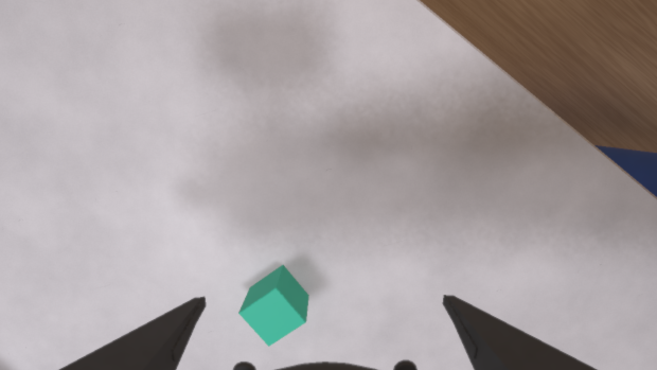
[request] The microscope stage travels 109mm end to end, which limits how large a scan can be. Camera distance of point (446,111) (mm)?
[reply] 211mm
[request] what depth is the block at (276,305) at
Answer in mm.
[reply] 207mm
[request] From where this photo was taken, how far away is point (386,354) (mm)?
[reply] 255mm
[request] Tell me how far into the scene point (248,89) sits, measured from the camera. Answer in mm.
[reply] 207mm
